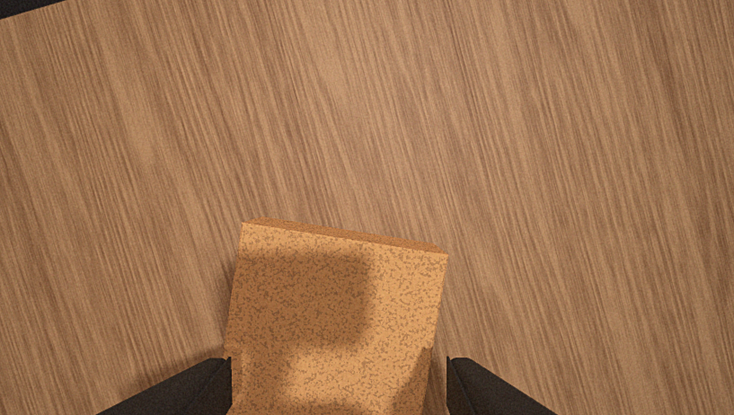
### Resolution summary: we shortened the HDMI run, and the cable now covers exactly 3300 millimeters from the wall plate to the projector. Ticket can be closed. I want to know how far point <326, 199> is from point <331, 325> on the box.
Roughly 59 millimeters

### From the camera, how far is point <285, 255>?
Roughly 162 millimeters

